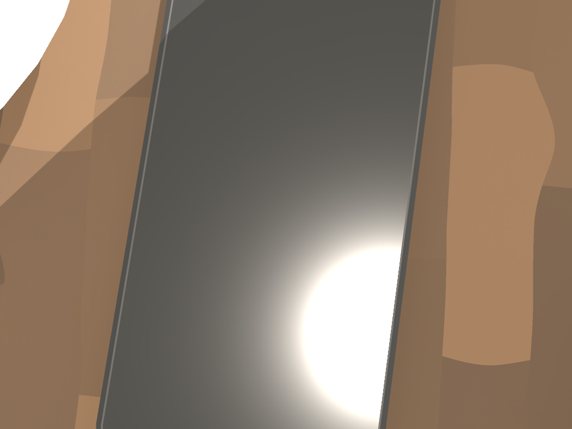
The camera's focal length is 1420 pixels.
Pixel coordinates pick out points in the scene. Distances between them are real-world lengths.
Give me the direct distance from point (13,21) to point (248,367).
Approx. 0.108 m
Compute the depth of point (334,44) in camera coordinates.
Approx. 0.374 m
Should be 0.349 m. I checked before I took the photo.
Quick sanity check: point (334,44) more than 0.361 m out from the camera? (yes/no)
No
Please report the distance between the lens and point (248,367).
Approx. 0.334 m
